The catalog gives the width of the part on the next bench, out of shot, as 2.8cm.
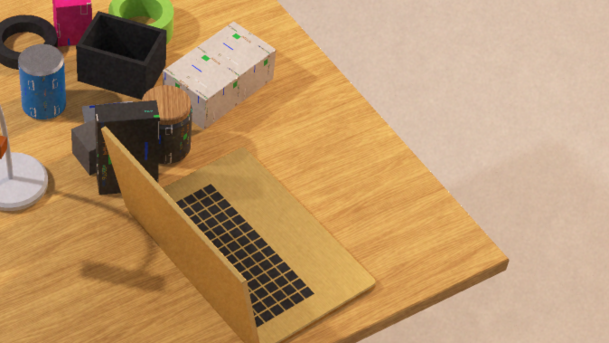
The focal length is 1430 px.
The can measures 7cm across.
